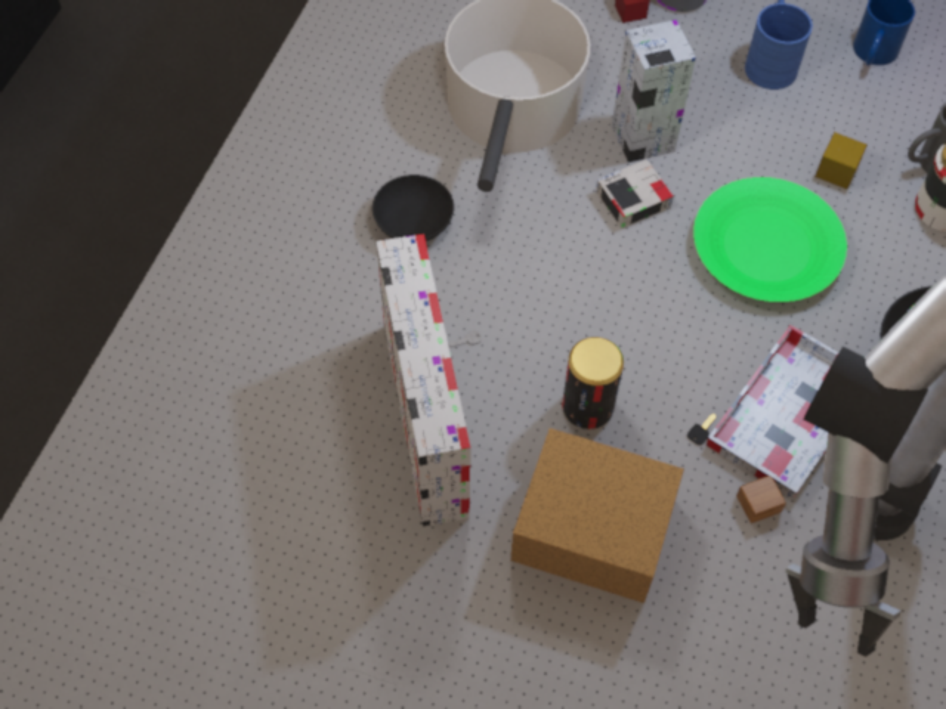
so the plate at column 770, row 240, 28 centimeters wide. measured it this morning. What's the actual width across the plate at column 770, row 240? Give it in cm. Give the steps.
Physical size ≈ 28.0 cm (as stated)
So the width is 28.0 cm.
